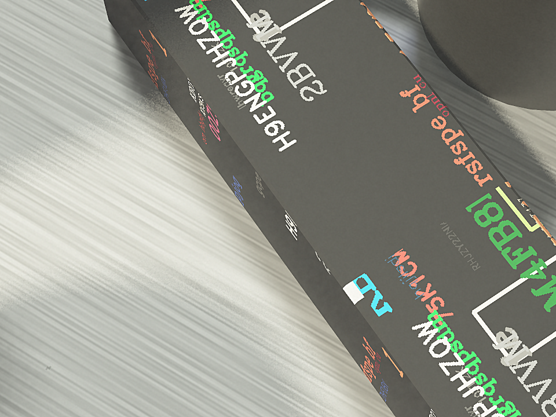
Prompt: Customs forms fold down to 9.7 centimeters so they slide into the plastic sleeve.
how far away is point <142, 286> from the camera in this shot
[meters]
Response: 0.348 m

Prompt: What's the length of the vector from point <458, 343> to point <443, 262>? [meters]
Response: 0.018 m

